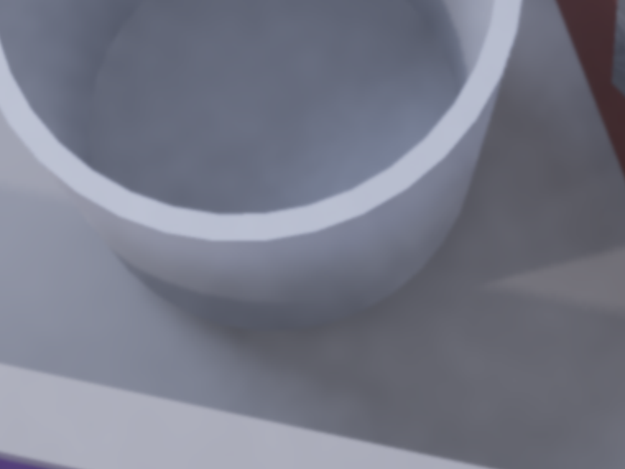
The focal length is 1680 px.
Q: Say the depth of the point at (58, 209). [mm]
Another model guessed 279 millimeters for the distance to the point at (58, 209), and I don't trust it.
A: Estimated at 270 millimeters.
